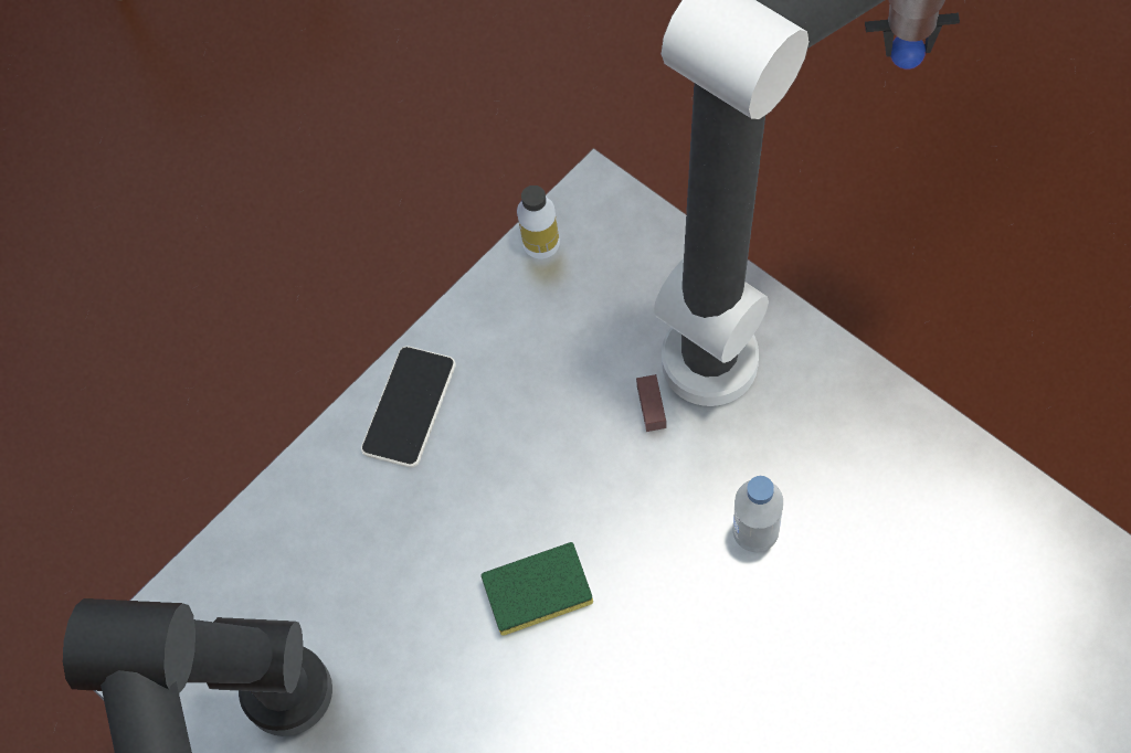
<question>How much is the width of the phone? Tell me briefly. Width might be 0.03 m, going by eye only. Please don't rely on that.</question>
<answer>Somewhere near 0.07 m.</answer>
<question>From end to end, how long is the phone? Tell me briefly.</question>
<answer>Approximately 0.15 m.</answer>
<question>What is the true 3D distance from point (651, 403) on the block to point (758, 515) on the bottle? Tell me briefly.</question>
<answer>Close to 0.23 m.</answer>
